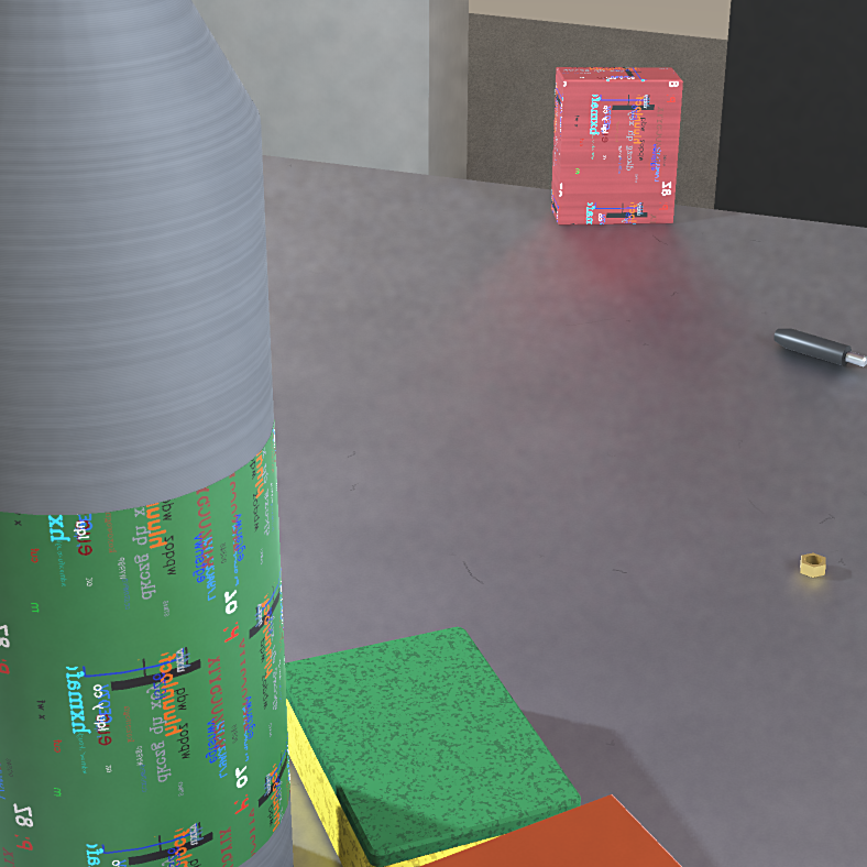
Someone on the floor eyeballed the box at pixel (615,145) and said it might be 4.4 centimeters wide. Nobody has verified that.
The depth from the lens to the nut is 67 centimeters.
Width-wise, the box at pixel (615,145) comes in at 7.3 centimeters.
